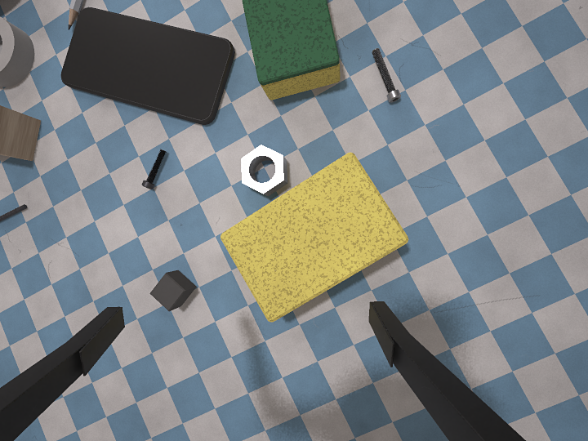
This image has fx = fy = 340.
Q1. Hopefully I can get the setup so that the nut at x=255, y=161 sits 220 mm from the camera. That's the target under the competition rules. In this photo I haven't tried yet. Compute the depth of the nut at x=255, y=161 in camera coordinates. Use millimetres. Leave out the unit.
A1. 261

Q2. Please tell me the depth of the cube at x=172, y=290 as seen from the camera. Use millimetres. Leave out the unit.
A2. 257

